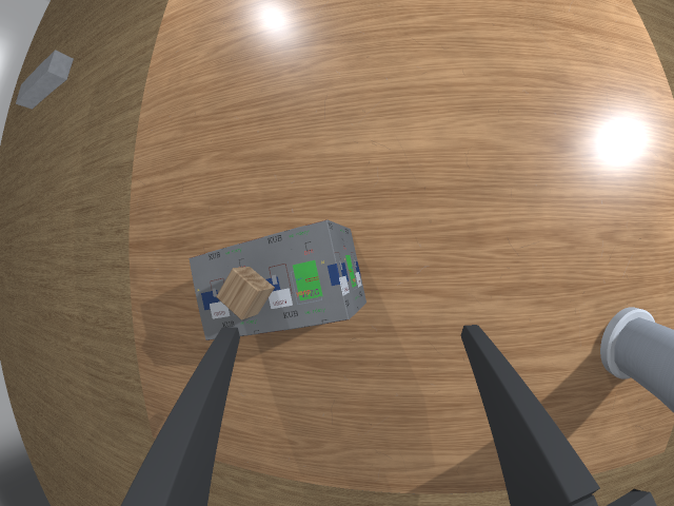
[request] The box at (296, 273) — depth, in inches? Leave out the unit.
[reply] 10.8
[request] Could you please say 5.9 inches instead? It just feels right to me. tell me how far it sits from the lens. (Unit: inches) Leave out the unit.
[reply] 10.8
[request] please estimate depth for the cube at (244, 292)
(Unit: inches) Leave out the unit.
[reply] 9.9
